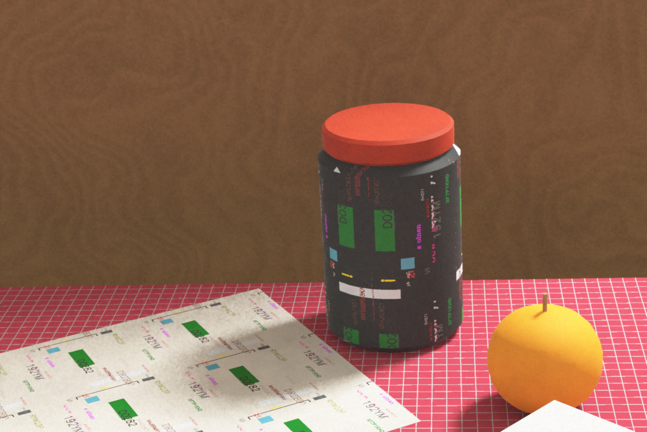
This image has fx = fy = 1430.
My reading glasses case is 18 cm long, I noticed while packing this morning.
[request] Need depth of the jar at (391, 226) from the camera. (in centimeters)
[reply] 82
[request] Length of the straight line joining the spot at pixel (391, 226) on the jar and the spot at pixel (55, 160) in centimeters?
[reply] 35
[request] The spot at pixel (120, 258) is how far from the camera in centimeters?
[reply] 109
